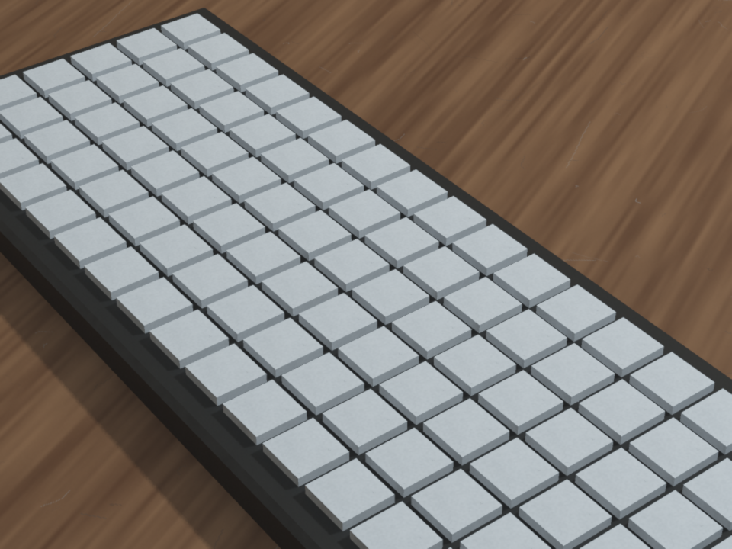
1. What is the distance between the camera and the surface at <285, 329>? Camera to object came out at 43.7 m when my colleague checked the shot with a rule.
Roughly 43.7 cm. The 43.7 m figure must have the wrong number or unit.
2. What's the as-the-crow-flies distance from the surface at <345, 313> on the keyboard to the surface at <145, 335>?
Straight line: 5.7 cm.
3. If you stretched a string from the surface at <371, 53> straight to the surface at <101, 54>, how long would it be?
Estimated: 10.4 cm.
